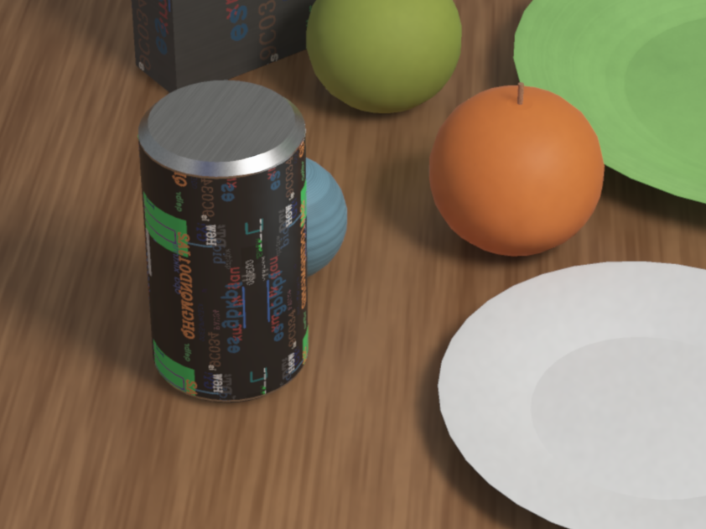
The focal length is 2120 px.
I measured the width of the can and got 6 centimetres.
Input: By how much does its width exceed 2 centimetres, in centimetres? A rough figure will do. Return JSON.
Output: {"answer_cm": 4}
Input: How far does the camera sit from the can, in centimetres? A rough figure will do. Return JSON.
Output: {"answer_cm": 77}
